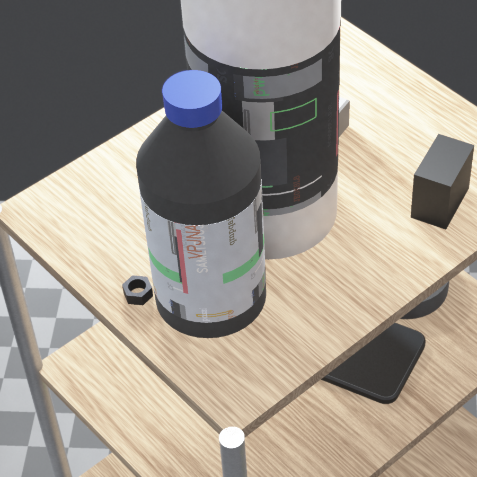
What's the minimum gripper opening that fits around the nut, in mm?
Just about 17 millimetres.
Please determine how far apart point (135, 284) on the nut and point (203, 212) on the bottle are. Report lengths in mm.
Roughly 123 millimetres in a straight line.
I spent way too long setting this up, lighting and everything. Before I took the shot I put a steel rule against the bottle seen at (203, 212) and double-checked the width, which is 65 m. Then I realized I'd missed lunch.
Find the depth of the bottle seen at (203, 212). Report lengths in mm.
It's 688 millimetres away.
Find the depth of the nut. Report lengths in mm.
791 millimetres or so.
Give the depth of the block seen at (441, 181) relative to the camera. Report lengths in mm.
Roughly 800 millimetres from the viewpoint.
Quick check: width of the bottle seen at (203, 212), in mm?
Roughly 65 millimetres. The 65 m figure must have the wrong number or unit.
